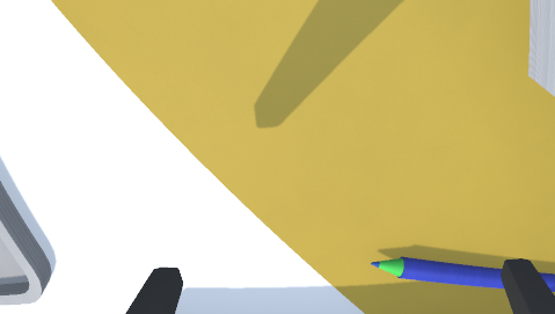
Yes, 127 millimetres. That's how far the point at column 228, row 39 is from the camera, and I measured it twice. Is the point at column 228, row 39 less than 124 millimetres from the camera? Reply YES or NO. NO
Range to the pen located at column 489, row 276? 160 millimetres
